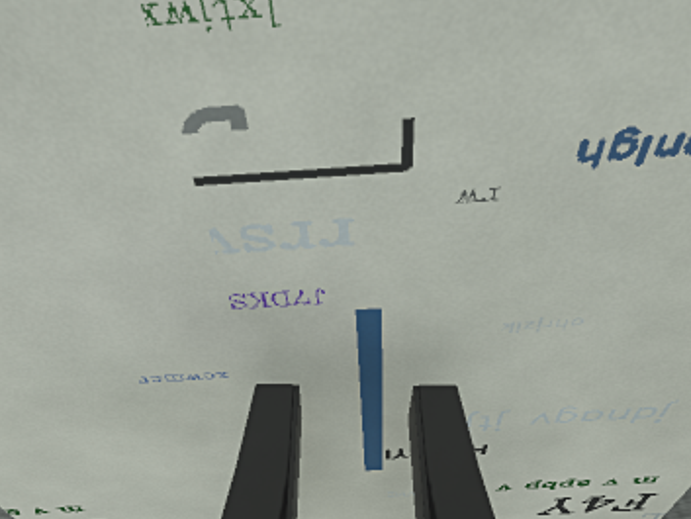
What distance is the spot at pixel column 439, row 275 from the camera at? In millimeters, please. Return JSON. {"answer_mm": 115}
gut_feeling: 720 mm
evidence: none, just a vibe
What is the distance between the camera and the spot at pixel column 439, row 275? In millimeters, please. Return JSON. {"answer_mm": 115}
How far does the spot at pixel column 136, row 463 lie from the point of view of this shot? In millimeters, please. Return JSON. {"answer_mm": 166}
